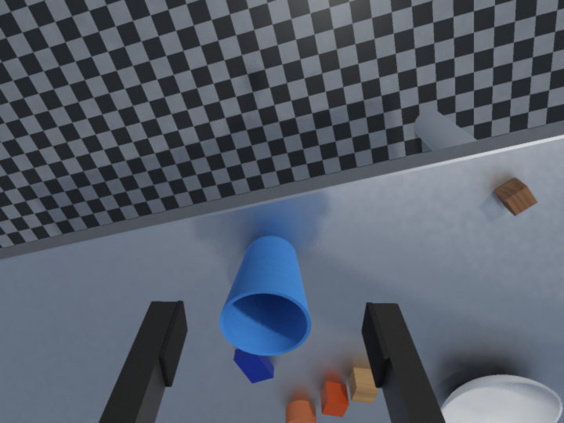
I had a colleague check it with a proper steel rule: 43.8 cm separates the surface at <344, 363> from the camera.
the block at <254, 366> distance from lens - 42.2 cm
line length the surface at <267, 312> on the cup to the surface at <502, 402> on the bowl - 35.9 cm
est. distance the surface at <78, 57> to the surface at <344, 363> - 111.2 cm
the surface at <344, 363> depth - 43.8 cm
